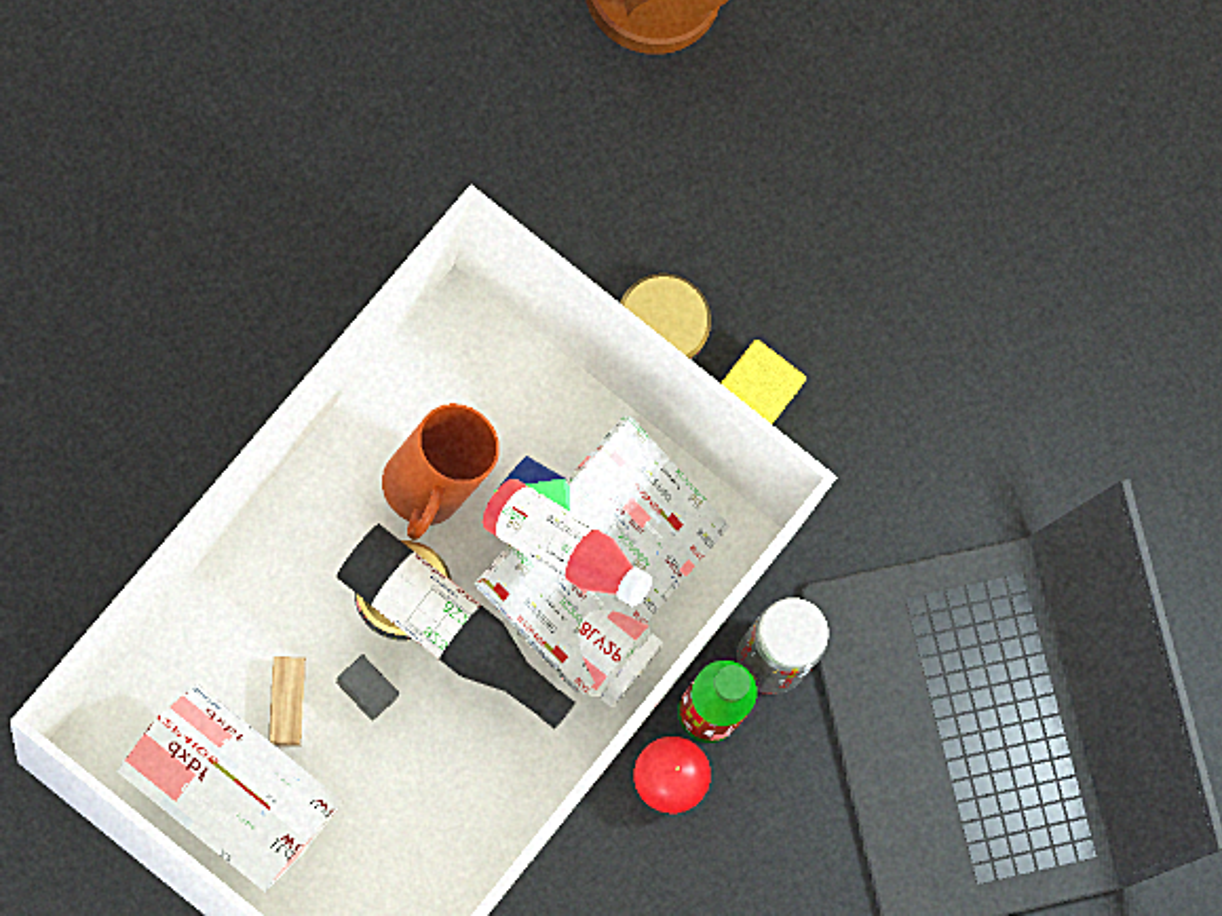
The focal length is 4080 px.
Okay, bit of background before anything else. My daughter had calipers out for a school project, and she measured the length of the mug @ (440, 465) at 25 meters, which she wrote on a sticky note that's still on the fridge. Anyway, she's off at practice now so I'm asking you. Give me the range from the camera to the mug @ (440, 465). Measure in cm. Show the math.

25 meters can't be right, so I'll go by the picture.
Actual span: about 11.7 cm
Edge pixels: (397, 512), (483, 415)
Span in the image = sqrt((483 - 397)^2 + (512 - 415)^2) = 130 px
Distance from the camera = focal length * actual span / span in the image = 4080 * 11.7 / 130 = 367.2 cm
